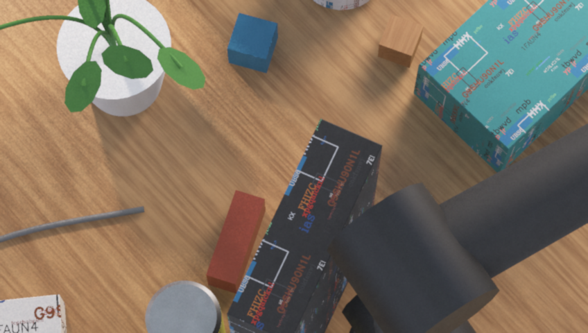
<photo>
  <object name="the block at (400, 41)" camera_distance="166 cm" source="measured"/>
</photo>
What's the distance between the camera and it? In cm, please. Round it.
166
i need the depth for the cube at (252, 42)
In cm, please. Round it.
165
